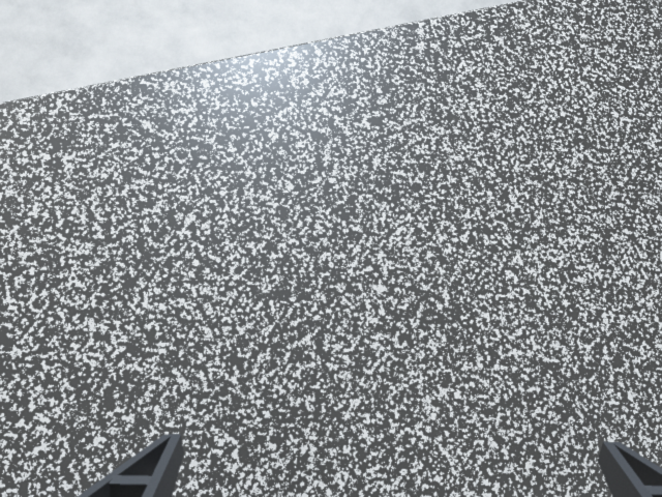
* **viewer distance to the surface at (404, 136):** 19.6 cm.
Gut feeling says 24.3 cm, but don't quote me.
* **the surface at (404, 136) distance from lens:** 19.6 cm.
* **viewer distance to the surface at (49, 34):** 113.6 cm.
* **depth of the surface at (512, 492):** 16.6 cm.
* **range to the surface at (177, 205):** 17.6 cm.
